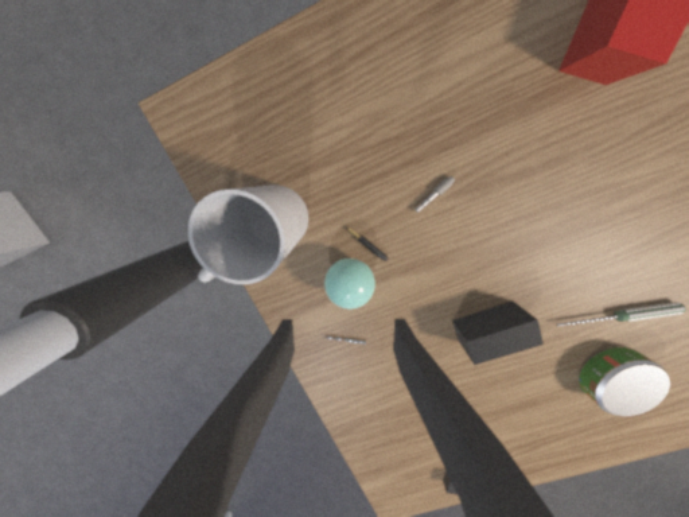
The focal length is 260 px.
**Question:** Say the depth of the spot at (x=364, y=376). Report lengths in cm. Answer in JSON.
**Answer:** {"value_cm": 37.1}

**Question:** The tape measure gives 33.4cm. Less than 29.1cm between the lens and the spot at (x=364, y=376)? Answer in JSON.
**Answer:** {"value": false}

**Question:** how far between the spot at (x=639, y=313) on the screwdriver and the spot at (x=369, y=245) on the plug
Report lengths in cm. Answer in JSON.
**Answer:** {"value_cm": 30.5}

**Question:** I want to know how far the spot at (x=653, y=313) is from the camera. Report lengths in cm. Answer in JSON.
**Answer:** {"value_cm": 28.4}

